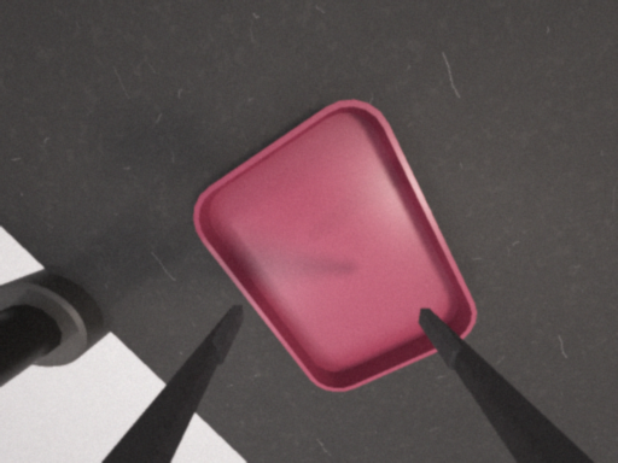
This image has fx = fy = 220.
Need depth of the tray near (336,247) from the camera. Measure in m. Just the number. 0.19
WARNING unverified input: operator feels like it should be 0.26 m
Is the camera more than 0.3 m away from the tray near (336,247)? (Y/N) N
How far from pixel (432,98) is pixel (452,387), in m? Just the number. 0.276
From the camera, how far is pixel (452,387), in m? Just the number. 0.234
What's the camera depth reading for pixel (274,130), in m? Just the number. 0.168
